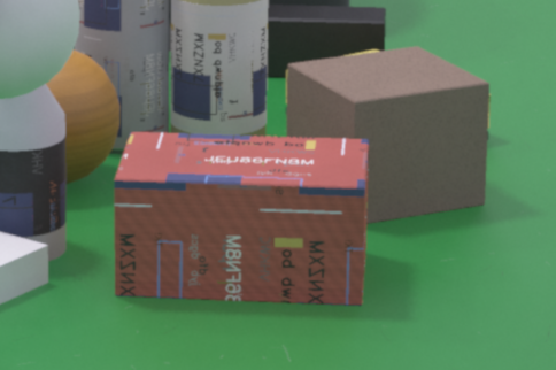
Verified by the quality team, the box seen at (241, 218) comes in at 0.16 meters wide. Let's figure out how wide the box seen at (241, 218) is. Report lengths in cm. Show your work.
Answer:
Physical size = 16.0 cm (your figure)
There's nothing to calculate: the width is 16.0 cm.
